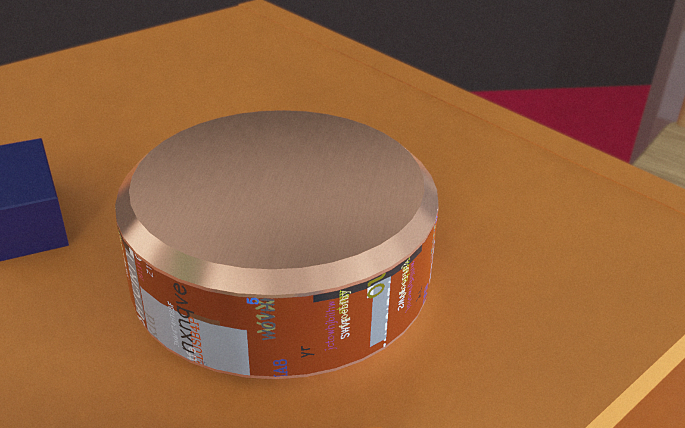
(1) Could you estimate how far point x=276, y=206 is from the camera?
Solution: 18.5 centimeters
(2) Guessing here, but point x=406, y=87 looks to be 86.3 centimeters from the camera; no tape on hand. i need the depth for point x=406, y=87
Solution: 32.3 centimeters
